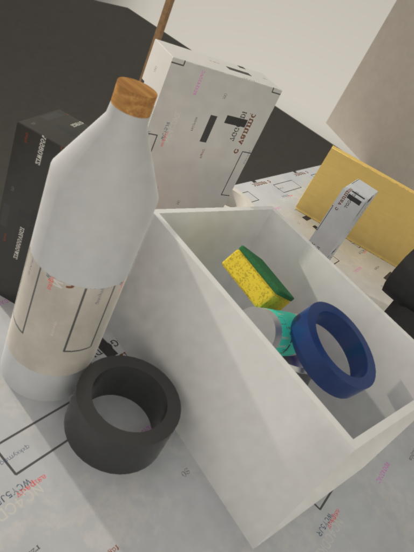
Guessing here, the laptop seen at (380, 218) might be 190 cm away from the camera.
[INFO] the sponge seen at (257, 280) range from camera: 51 cm
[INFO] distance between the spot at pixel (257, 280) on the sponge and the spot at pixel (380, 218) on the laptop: 60 cm
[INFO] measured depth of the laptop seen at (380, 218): 101 cm
